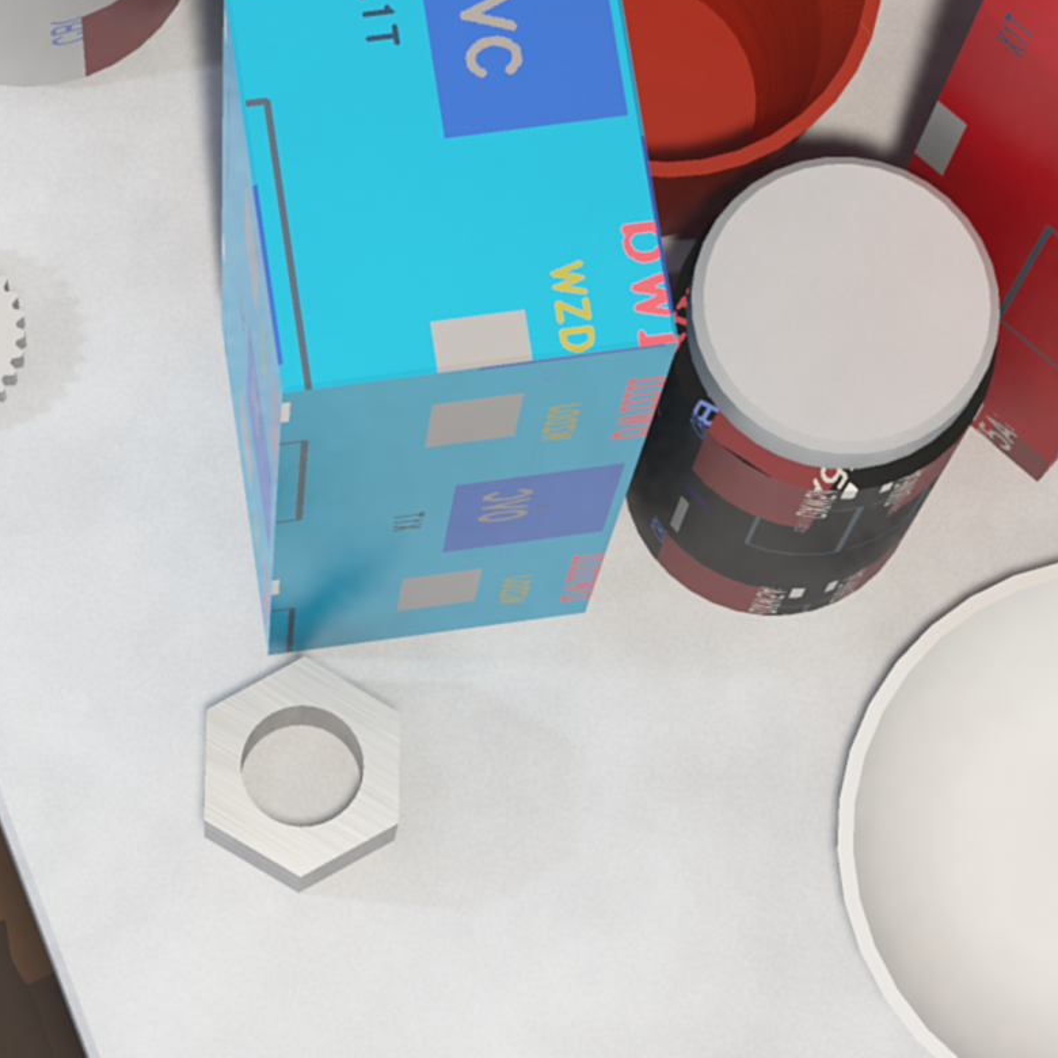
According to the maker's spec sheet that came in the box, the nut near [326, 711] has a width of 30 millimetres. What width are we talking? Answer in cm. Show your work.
Physical size = 3.0 cm (from the question)
Answer: 3.0 cm
